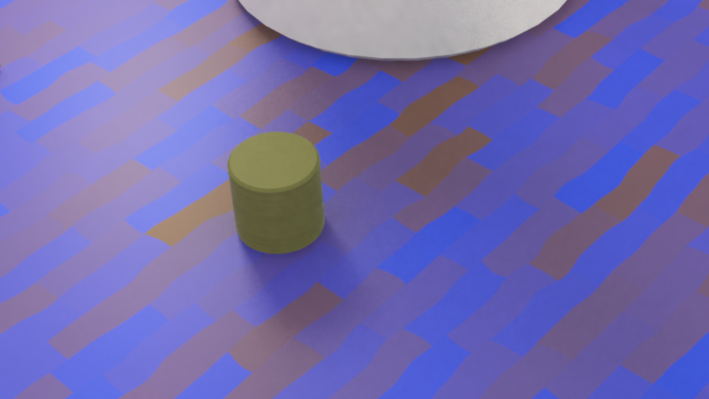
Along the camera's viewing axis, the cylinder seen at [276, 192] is 37 centimeters out.
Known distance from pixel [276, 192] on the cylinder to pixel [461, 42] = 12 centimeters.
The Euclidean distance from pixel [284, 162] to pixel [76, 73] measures 13 centimeters.
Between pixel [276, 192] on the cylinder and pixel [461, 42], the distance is 12 centimeters.
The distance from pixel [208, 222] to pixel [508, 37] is 14 centimeters.
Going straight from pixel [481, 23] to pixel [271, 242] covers 13 centimeters.
